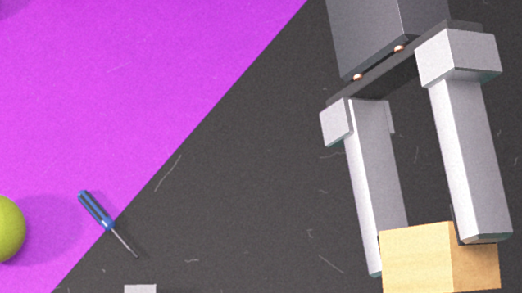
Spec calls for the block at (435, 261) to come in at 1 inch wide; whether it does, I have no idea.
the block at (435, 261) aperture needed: 1.3 inches
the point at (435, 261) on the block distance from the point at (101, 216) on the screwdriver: 18.6 inches
